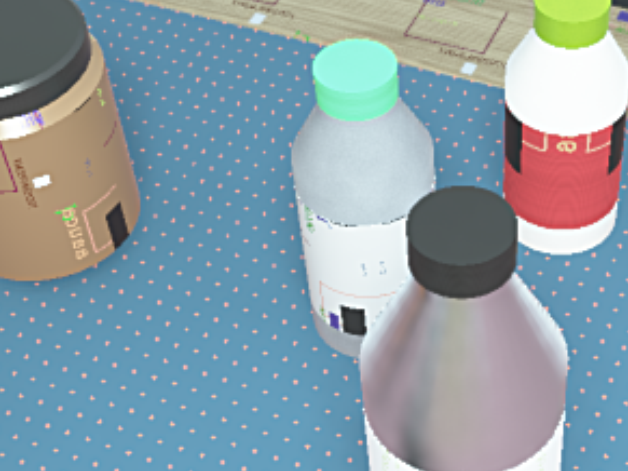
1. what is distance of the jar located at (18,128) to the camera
~21.8 inches
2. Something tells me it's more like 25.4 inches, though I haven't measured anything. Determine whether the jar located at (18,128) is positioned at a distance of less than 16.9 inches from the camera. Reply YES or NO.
NO
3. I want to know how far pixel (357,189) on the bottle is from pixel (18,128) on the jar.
~5.6 inches
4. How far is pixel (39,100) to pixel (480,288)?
~10 inches
